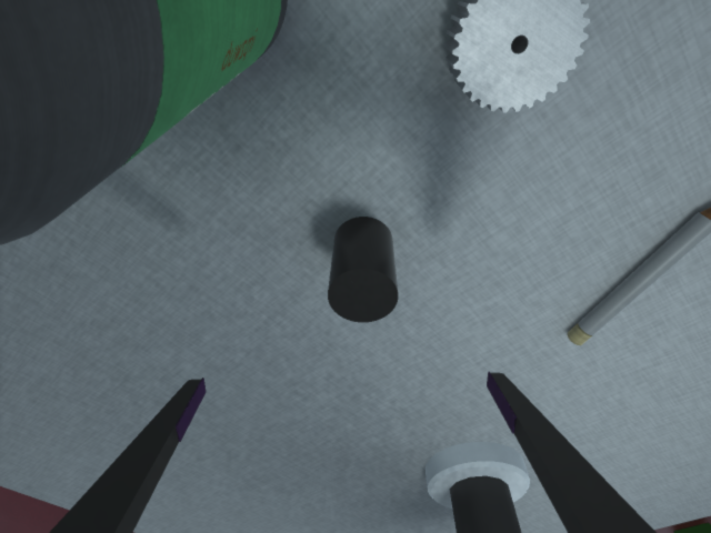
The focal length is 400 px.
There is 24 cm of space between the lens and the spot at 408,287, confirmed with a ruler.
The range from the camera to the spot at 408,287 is 24 cm.
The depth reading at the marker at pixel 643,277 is 22 cm.
